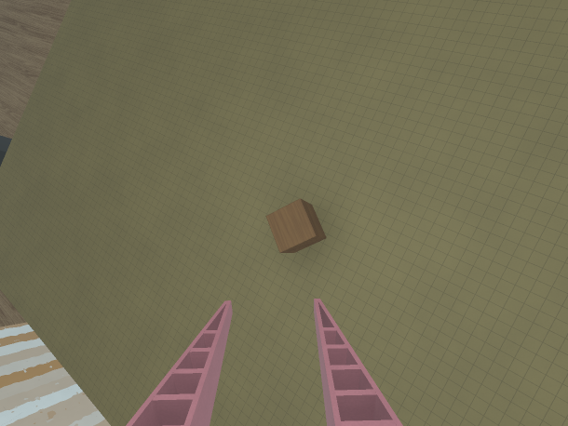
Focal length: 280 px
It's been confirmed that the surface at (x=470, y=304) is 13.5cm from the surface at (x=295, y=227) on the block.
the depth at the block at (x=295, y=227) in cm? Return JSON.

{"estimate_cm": 21.9}

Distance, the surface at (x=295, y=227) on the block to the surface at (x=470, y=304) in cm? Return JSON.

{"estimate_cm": 13.5}

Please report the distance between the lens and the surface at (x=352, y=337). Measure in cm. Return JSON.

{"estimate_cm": 22.2}

